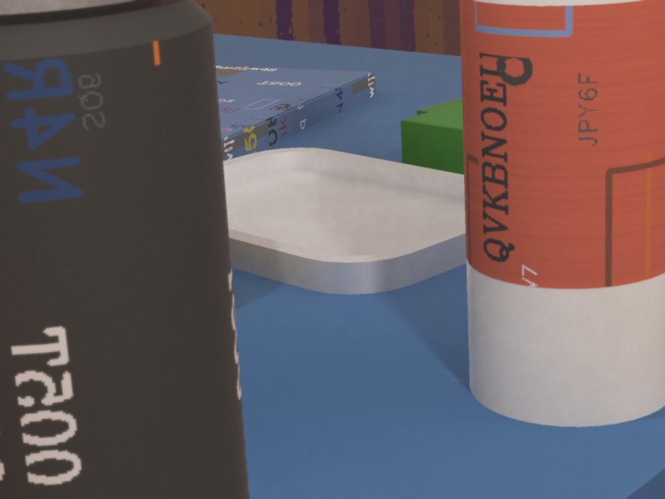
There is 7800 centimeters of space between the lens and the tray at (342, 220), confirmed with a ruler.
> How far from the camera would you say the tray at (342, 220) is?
Roughly 58.2 centimeters. The 7800 centimeters figure must have the wrong number or unit.
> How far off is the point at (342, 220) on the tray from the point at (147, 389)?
33 centimeters
